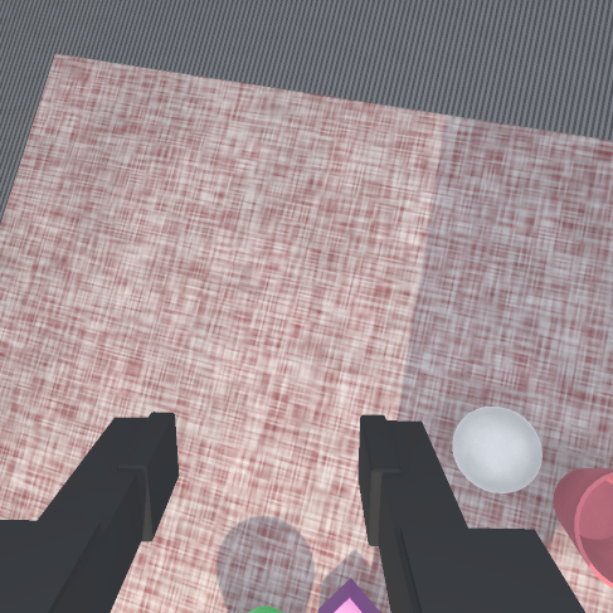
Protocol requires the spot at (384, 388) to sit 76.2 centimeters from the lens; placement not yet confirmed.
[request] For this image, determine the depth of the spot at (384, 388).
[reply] 46 centimeters
